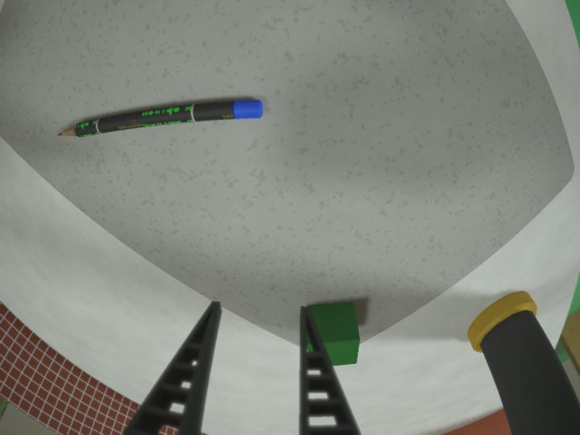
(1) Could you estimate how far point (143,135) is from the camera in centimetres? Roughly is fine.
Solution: The camera is 15 cm from point (143,135).
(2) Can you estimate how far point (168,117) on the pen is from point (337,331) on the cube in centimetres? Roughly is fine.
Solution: The distance is about 18 cm.
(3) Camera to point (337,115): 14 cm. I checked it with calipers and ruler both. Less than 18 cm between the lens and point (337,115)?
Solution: Yes.
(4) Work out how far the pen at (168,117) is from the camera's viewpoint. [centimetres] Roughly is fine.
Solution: The camera is 13 cm from the pen at (168,117).
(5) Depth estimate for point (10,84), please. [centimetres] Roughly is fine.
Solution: The camera is 12 cm from point (10,84).
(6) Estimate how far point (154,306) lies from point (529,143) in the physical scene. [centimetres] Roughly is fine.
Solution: 34 cm
